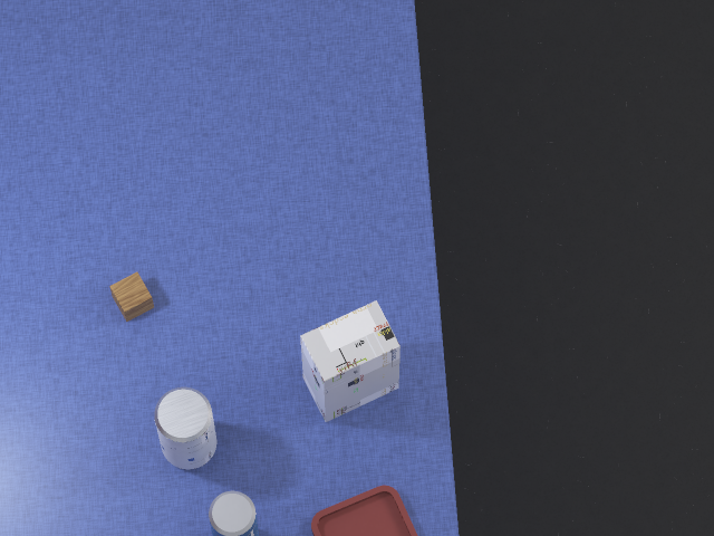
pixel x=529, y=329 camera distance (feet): 14
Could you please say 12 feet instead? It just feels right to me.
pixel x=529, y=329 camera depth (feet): 14
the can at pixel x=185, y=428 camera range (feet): 11
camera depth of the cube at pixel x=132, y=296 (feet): 11
